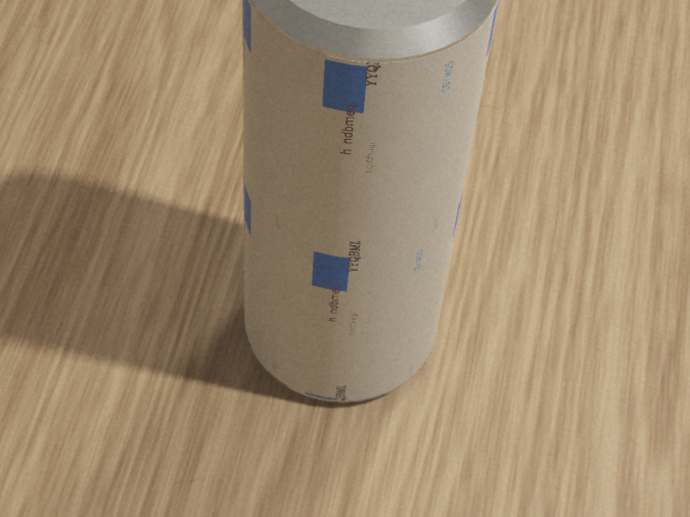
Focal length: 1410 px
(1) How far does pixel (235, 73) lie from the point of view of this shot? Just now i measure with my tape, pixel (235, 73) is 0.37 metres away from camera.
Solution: Based on your figure, 0.37 metres.
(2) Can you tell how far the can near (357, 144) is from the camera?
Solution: The depth is 0.24 metres.
